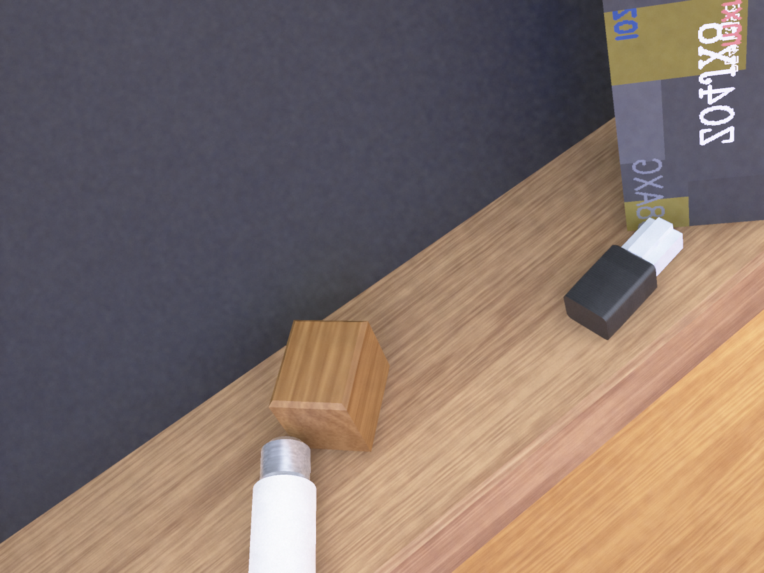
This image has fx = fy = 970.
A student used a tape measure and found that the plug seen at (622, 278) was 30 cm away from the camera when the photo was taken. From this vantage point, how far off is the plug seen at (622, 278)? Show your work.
Depth = 30.0 cm, as given
There's nothing to calculate: the depth is 30.0 cm.
